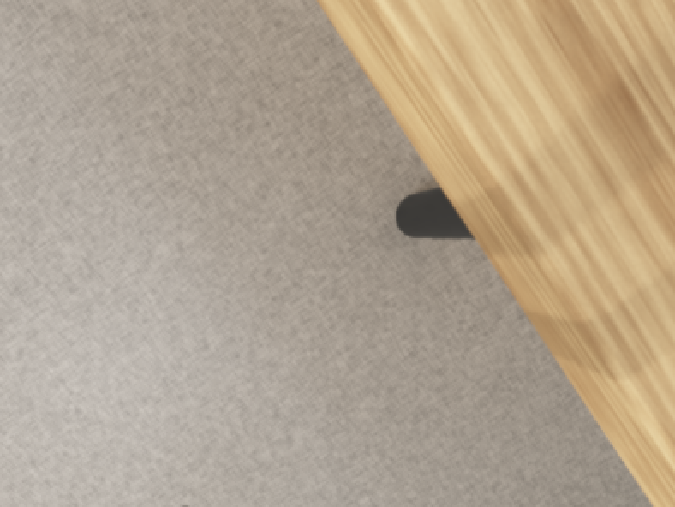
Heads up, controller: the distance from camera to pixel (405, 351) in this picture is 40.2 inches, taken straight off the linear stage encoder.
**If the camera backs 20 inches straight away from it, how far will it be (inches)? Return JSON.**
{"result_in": 60.2}

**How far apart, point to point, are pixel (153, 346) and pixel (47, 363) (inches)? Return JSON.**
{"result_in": 8.1}

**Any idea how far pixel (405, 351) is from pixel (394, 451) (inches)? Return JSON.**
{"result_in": 8}

